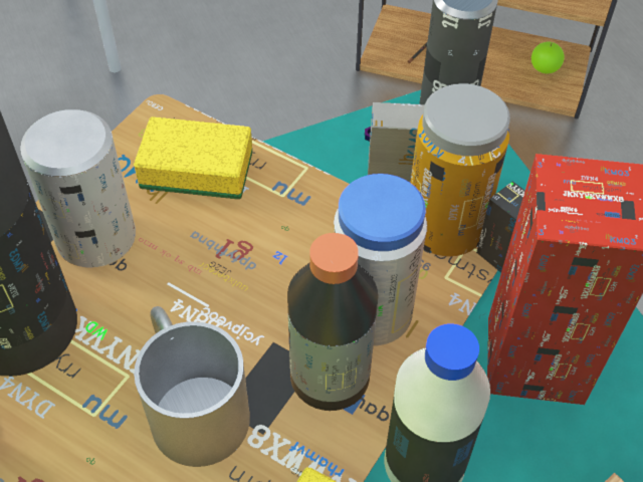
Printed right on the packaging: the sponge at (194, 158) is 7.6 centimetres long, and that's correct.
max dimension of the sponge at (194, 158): 7.6 centimetres.
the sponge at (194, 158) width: 5.1 centimetres.
